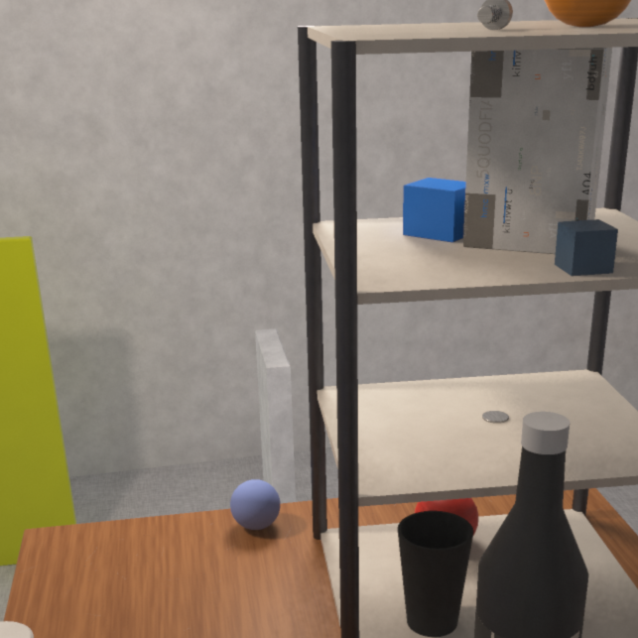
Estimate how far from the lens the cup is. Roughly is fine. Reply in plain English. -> It's roughly 0.84m from the lens.
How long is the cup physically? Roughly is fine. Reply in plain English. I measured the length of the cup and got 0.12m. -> 0.12m end to end.
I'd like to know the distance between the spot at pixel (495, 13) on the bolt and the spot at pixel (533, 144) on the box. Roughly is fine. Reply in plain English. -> 0.11m
